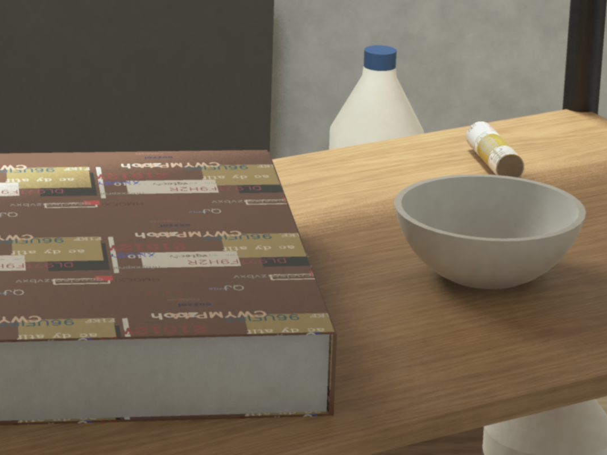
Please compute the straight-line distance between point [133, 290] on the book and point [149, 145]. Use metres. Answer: Around 2.701m, point to point.
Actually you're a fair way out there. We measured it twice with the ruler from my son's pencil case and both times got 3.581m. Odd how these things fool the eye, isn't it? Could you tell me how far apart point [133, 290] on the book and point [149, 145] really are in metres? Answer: It comes to 3.581m.
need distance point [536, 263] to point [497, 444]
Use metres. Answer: Straight line: 0.261m.
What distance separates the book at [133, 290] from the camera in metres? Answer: The depth is 1.278m.
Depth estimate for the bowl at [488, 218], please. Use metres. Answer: It's 1.472m away.
